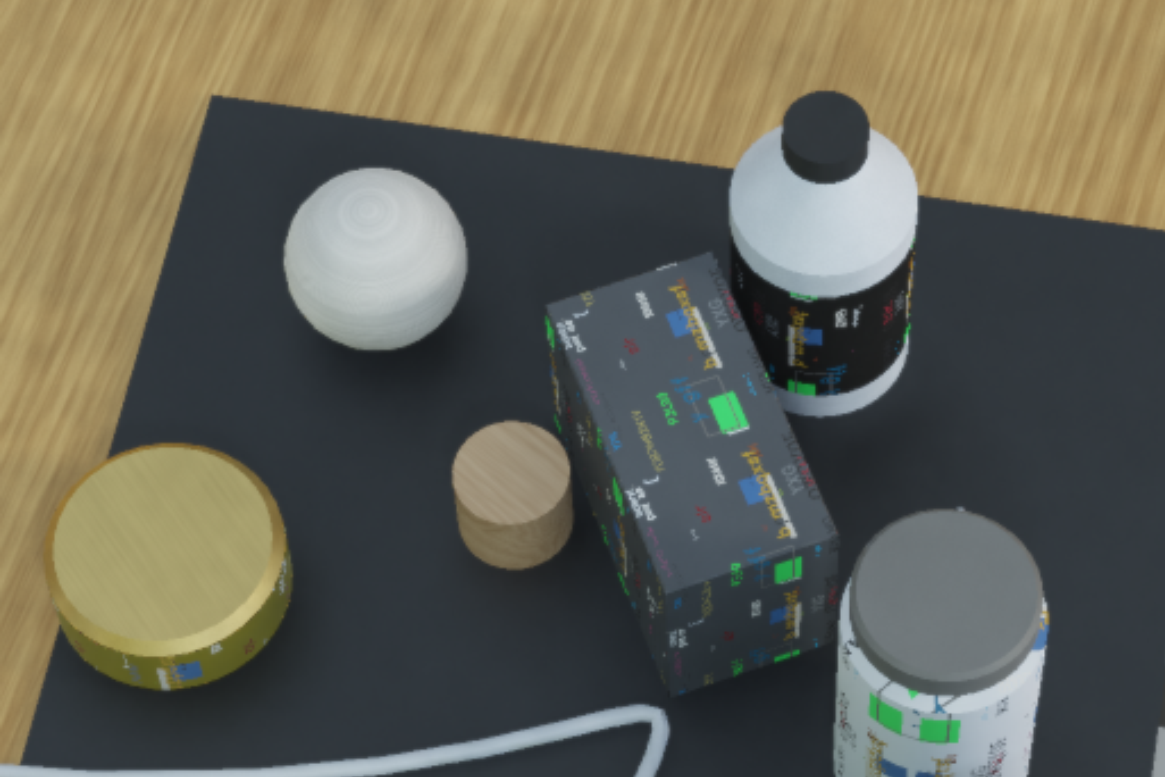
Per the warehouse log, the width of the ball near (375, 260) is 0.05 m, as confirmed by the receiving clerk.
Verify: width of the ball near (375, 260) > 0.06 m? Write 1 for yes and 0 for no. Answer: 0
